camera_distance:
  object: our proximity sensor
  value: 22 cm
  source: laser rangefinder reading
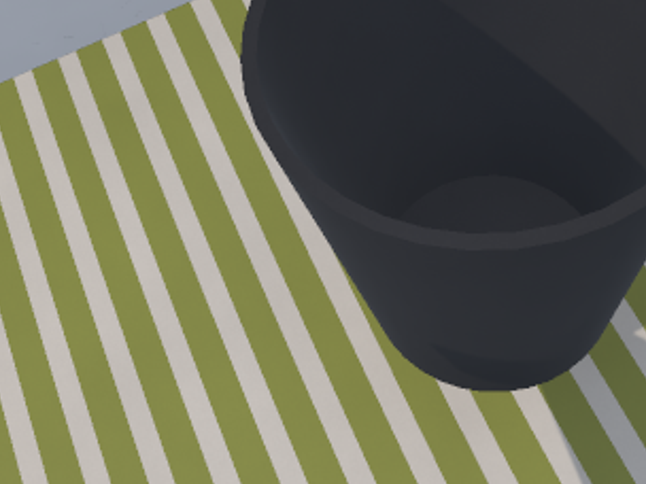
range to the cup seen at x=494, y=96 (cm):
27.4
